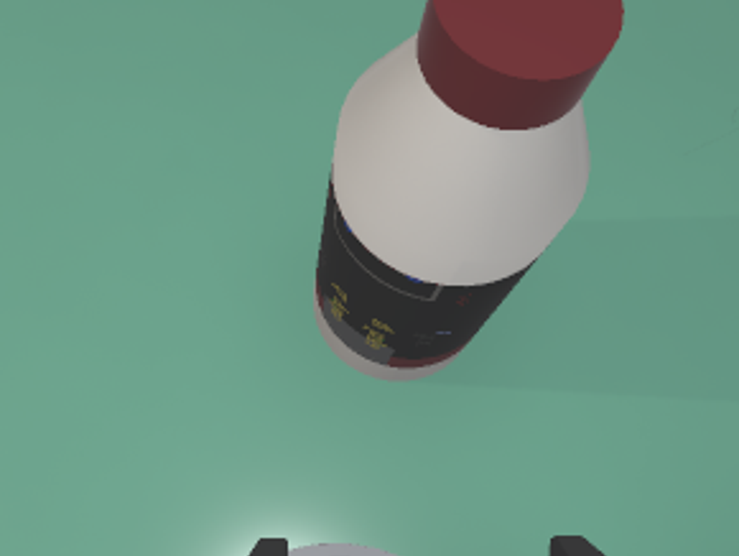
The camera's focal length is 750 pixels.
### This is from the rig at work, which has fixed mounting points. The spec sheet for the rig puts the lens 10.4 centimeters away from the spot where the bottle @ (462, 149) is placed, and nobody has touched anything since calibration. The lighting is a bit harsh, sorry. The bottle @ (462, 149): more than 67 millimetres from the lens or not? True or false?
True

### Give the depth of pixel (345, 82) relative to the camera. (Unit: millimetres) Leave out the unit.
213

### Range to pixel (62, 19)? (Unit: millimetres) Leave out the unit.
210

